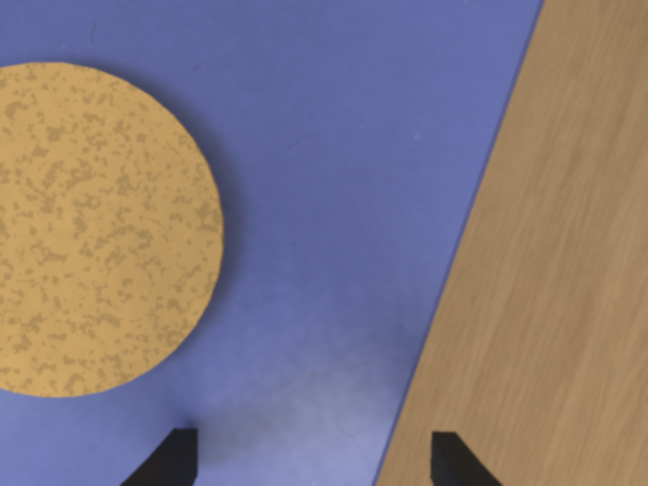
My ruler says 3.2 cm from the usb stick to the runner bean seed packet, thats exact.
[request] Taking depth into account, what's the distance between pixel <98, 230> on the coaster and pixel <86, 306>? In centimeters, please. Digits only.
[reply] 2
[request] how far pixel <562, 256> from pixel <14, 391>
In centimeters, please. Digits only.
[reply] 90.8
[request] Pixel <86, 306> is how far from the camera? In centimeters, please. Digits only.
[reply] 14.2
